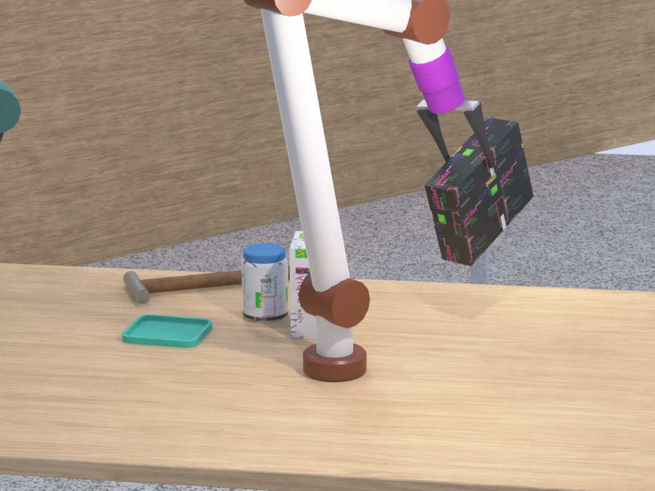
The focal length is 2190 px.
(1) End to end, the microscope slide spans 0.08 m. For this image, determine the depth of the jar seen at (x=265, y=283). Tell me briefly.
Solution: The camera is 3.72 m from the jar seen at (x=265, y=283).
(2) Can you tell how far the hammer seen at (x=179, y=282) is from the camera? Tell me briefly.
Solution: It's 3.9 m away.
